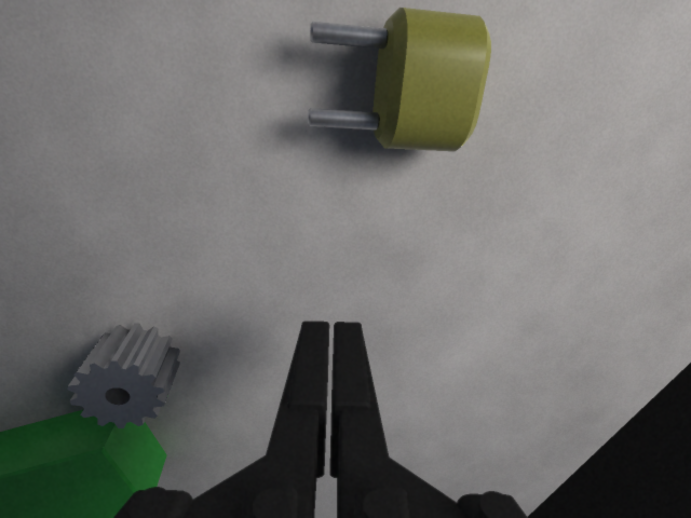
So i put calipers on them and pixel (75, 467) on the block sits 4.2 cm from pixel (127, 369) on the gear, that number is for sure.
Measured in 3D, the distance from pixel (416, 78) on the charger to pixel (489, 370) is 12.4 cm.
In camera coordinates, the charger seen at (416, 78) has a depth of 8.8 cm.
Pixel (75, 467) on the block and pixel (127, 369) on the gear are 4.2 cm apart.
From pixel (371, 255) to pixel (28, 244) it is 10.5 cm.
